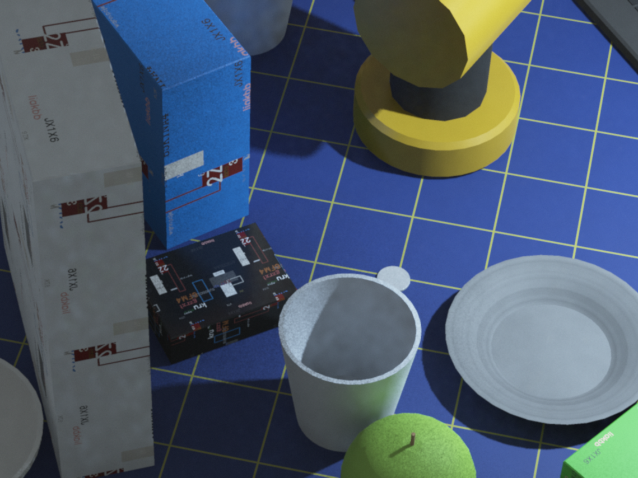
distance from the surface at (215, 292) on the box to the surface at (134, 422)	0.133 metres
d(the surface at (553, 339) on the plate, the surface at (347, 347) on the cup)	0.143 metres
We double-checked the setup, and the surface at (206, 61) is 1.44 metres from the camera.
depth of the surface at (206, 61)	1.44 metres
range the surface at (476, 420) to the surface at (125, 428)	0.246 metres
